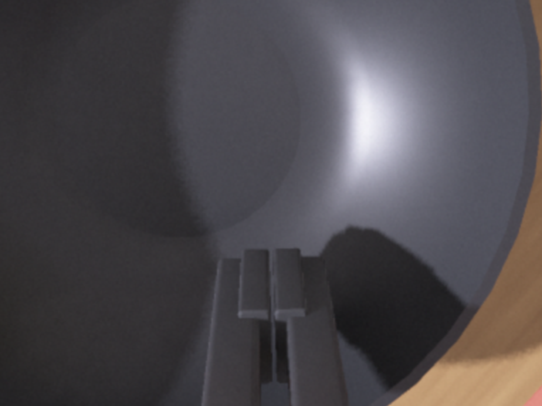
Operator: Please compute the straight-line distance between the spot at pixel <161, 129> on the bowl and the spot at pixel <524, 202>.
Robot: 91 millimetres
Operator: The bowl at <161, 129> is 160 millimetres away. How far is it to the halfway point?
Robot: 80 millimetres
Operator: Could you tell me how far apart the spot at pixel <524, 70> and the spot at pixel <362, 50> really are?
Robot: 43 millimetres
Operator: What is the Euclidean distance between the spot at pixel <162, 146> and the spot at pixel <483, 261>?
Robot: 85 millimetres
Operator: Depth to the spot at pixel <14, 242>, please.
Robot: 153 millimetres
